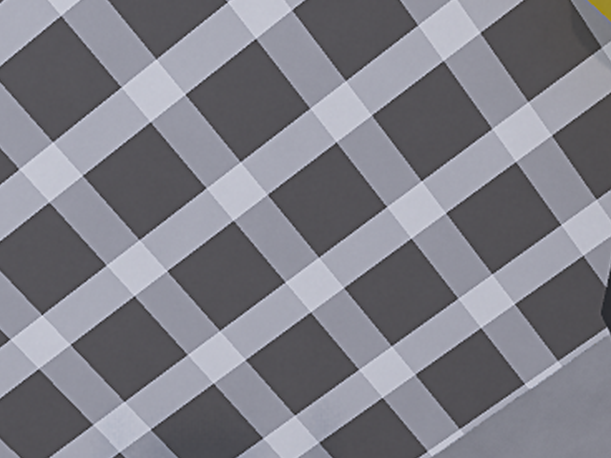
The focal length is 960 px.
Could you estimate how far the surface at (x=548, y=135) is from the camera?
around 16 inches
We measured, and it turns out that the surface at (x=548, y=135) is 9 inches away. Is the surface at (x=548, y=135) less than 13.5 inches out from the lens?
yes
